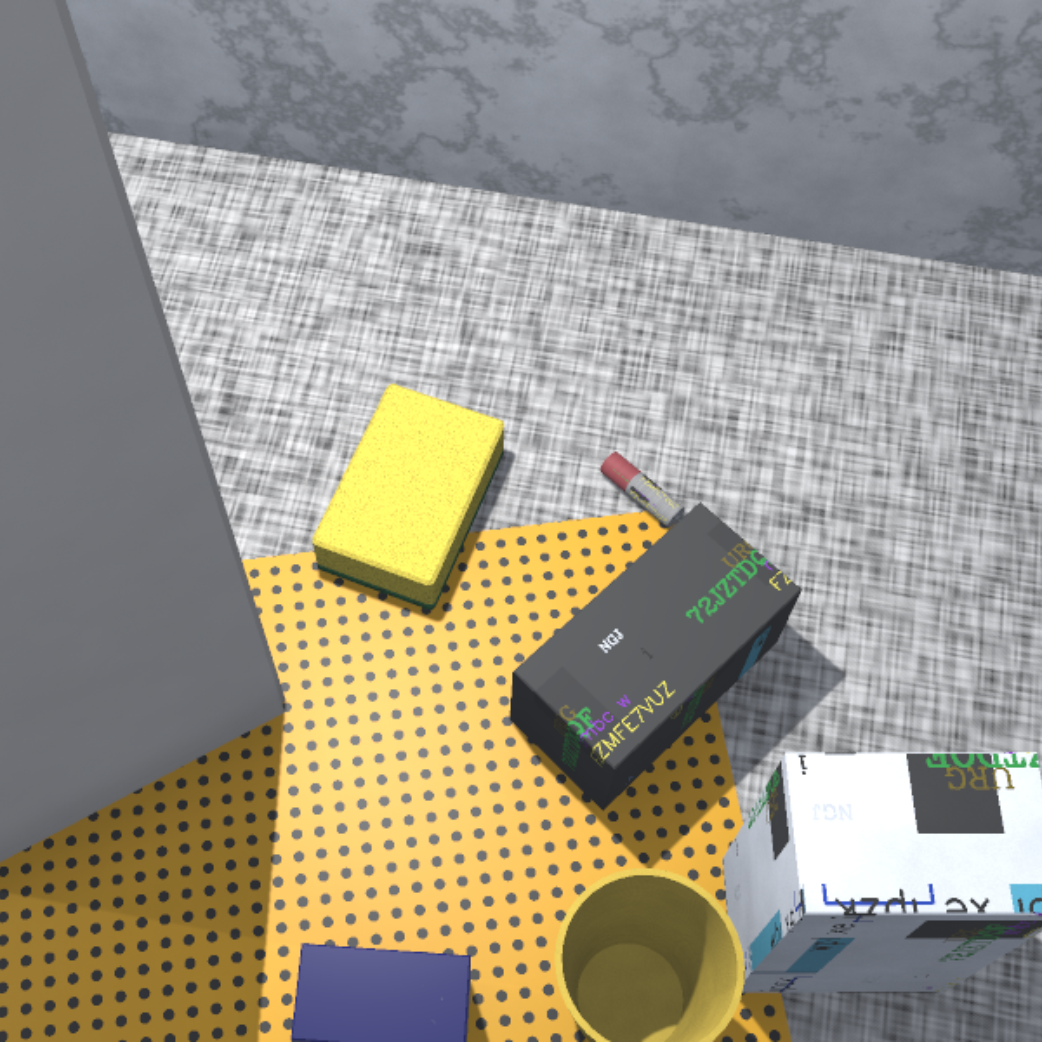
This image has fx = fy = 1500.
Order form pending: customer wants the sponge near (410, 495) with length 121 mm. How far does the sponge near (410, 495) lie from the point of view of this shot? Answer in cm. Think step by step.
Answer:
Real span ≈ 11.0 cm
Edge pixels: (368, 585), (449, 402)
Span in pixels = √((449 − 368)² + (585 − 402)²) = 200 px
Depth = focal length × real span / span in pixels = 1500 × 11.0 / 200 = 82.5 cm
